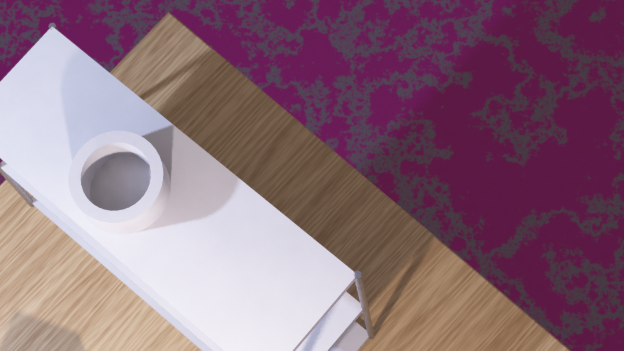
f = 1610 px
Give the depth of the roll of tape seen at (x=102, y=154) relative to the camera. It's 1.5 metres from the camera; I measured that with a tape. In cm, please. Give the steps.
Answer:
Depth = 150.0 cm (from the question)
There's nothing to calculate: the depth is 150.0 cm.
